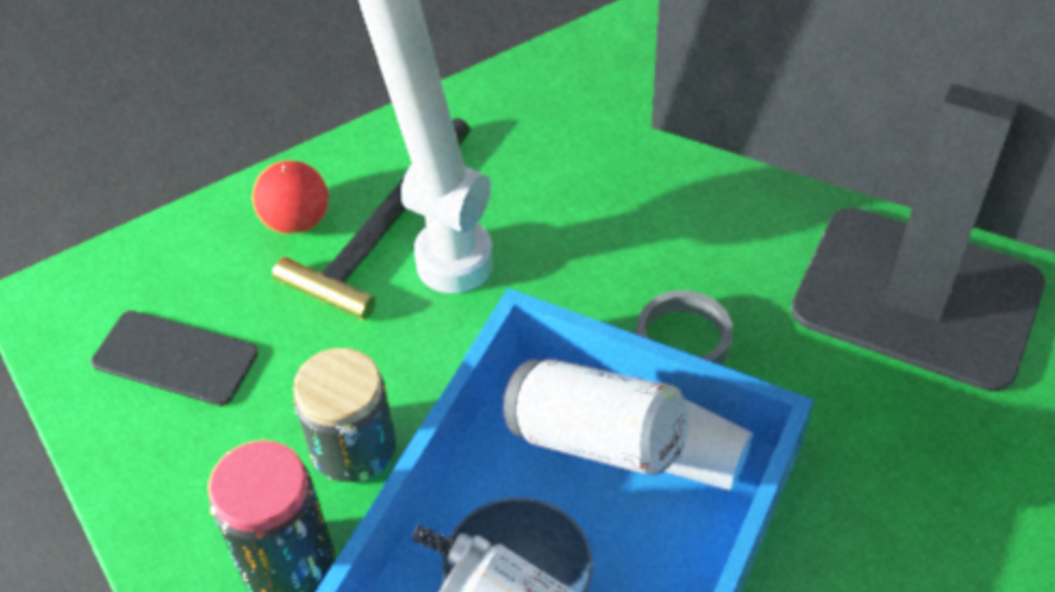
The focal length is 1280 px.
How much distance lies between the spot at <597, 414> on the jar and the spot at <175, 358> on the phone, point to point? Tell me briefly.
They're about 18 inches apart.
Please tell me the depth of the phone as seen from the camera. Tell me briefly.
Roughly 49.8 inches.
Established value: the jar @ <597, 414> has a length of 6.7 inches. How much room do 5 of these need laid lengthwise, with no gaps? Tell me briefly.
That would be 33.5 inches.
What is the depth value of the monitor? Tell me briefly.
45.2 inches from the camera.
